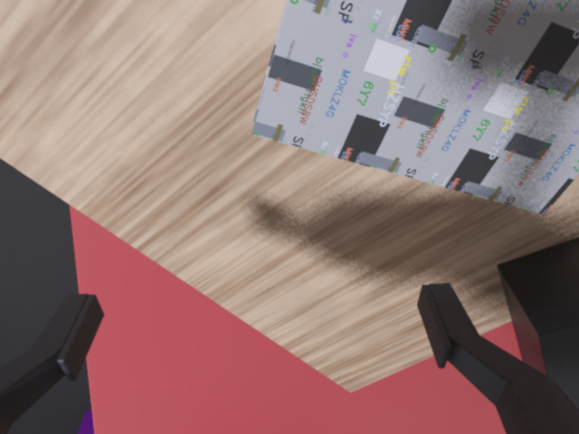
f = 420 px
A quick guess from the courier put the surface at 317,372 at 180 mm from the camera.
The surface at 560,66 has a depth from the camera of 182 mm.
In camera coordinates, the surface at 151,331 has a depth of 319 mm.
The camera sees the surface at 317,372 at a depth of 361 mm.
